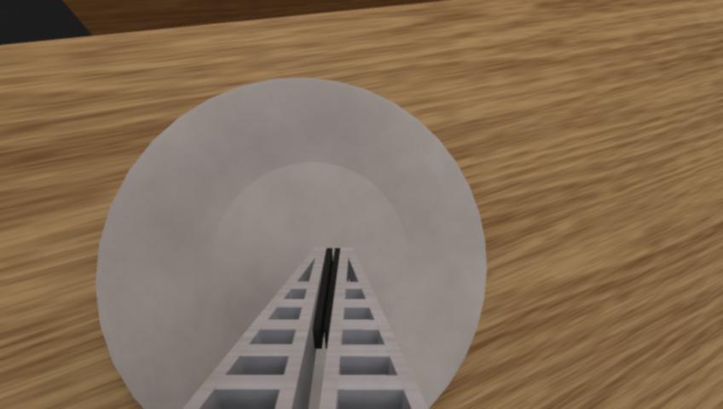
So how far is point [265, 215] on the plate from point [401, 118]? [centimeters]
About 10.2 centimetres.

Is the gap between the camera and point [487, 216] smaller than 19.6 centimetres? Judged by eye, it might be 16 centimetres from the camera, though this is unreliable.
No.

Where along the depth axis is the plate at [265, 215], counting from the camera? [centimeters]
About 18.9 centimetres.

